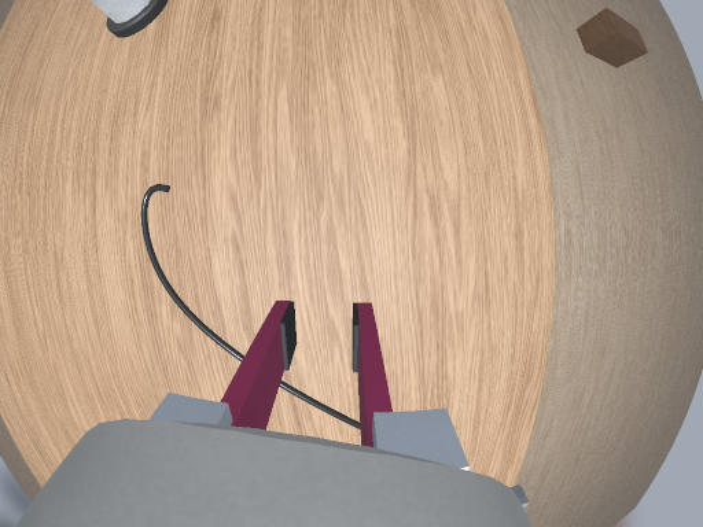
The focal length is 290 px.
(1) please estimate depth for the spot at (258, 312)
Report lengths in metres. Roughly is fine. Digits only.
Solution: 0.25
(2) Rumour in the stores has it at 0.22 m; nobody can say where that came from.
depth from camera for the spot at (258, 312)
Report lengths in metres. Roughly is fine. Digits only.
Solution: 0.25
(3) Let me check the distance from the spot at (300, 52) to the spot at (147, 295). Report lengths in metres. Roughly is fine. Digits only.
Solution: 0.28
